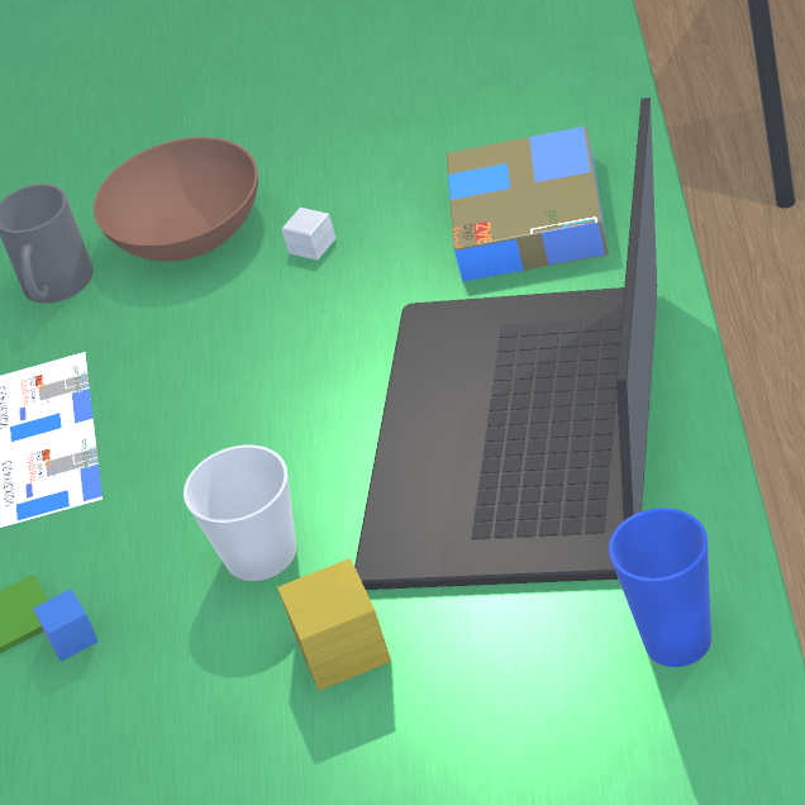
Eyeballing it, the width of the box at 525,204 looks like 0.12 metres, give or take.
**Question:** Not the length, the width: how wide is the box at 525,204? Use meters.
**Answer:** 0.14 metres

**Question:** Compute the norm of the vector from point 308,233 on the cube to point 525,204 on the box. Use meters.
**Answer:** 0.21 metres

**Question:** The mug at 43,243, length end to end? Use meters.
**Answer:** 0.12 metres

